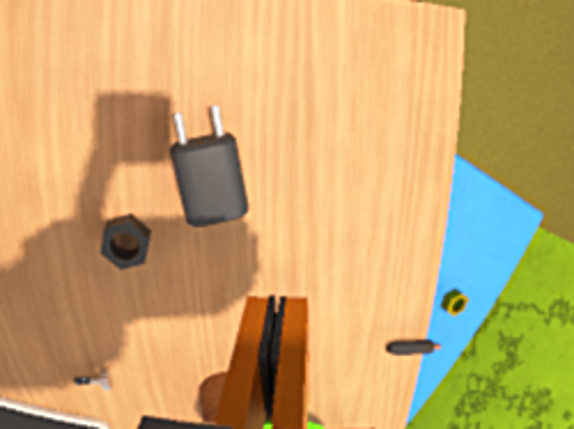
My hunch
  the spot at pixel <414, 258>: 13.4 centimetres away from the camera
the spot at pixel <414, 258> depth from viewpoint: 28 centimetres
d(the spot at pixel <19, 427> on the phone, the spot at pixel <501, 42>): 135.7 centimetres
